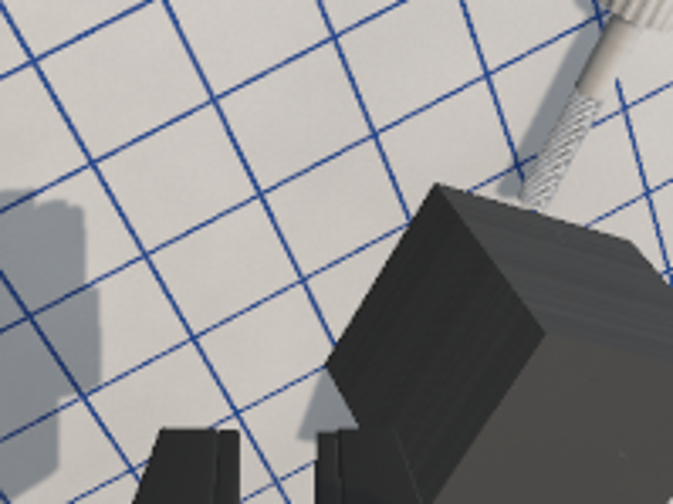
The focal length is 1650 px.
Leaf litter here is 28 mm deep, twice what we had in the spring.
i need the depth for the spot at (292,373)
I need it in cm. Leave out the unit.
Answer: 30.1
